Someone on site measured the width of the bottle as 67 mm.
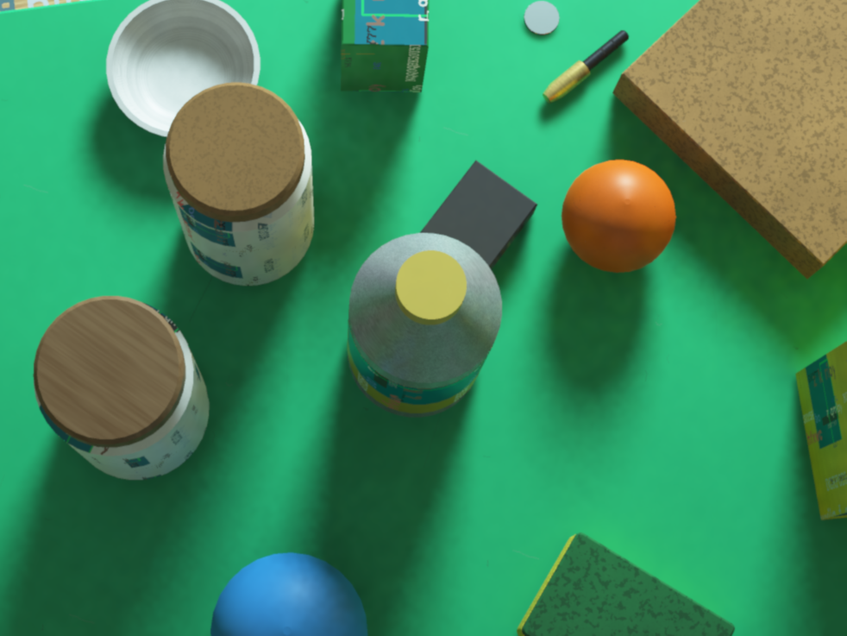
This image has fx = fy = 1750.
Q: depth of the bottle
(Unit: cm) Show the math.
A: True size = 6.7 cm, as given
Endpoints: (349, 321), (498, 329)
Size in the image = sqrt((498 - 349)^2 + (329 - 321)^2) = 149 px
Distance = focal length * true size / size in the image = 1750 * 6.7 / 149 = 78.7 cm
